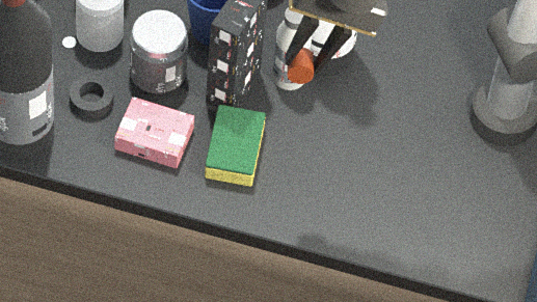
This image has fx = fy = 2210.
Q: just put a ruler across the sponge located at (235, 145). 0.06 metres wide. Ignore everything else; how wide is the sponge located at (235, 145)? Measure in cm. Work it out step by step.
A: Real size: about 6.0 cm (given)
So the width is 6.0 cm.
